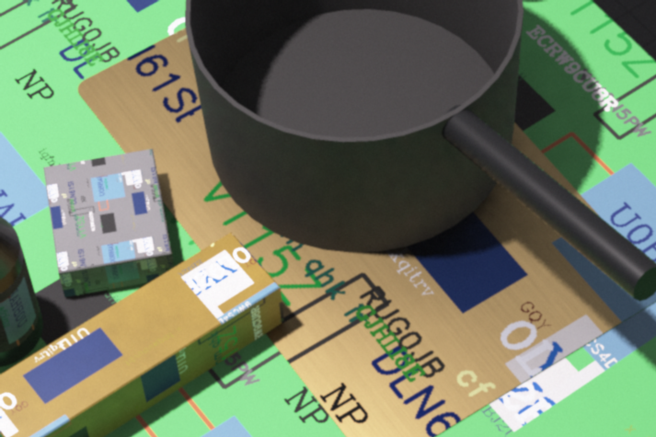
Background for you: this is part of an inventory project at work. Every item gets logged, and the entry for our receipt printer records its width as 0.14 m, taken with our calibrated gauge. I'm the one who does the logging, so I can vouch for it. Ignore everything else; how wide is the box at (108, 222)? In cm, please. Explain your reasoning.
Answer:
Distance from the camera ≈ 130.9 cm
Edges: (53, 232), (164, 212)
Size in pixels = √((164 − 53)² + (232 − 212)²) = 113 px
Focal length ≈ 2180 px
Physical size = distance from the camera × size in pixels / focal length = 130.9 × 113 / 2180 = 6.8 cm
